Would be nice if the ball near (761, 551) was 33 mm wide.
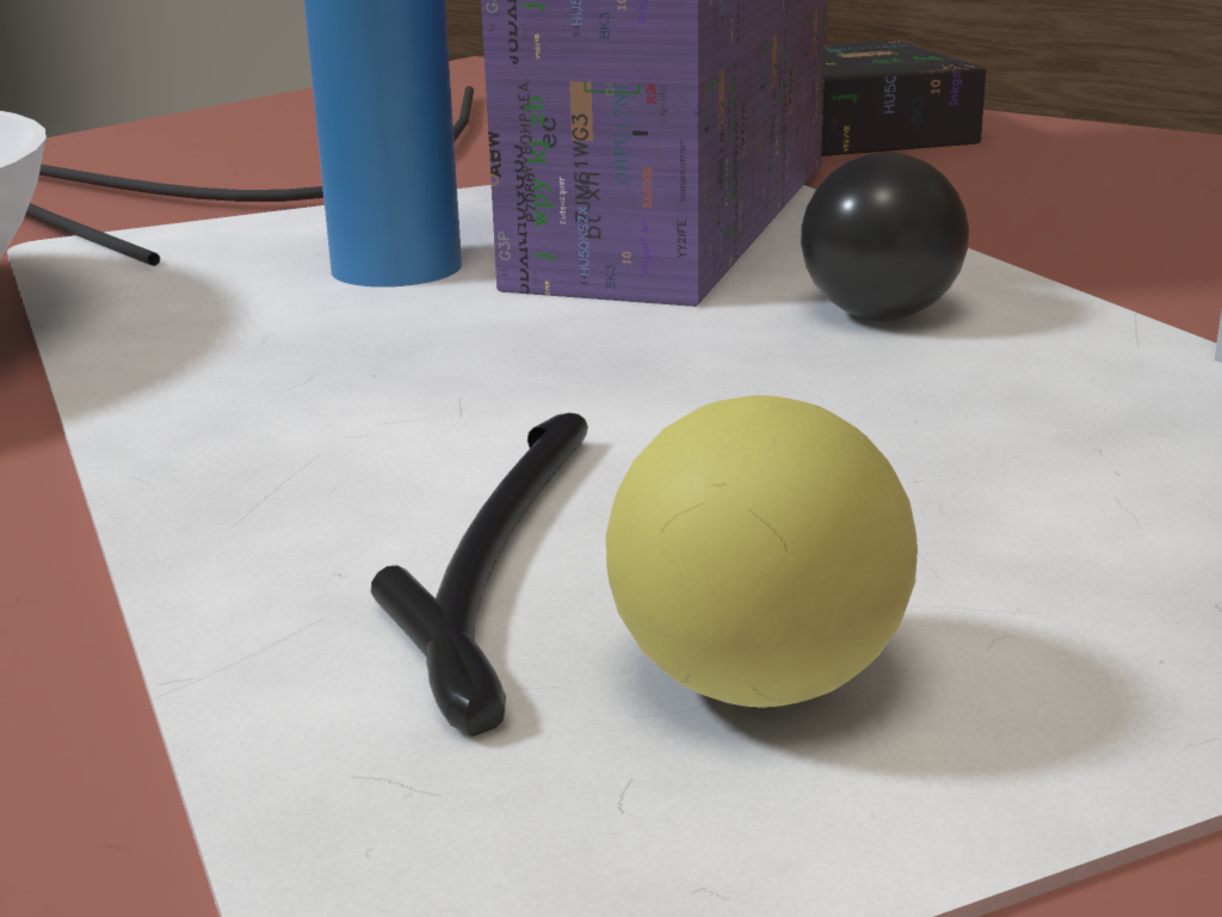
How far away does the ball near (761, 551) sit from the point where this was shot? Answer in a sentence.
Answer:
That's 189 mm.
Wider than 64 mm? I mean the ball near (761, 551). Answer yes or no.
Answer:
No
